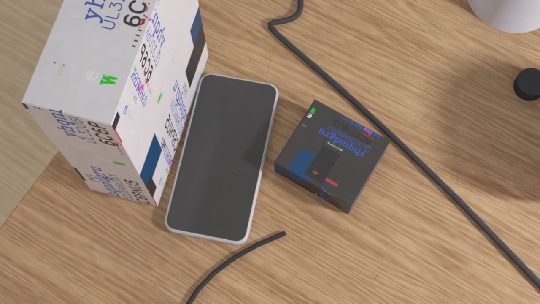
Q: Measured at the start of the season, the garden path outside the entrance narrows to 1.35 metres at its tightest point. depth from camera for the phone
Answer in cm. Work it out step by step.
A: True size: about 7.5 cm
Opposite edges: (182, 149), (263, 167)
Size in the image = sqrt((263 - 182)^2 + (167 - 149)^2) = 83 px
Focal length: about 760 px
Depth = focal length * true size / size in the image = 760 * 7.5 / 83 = 68.7 cm
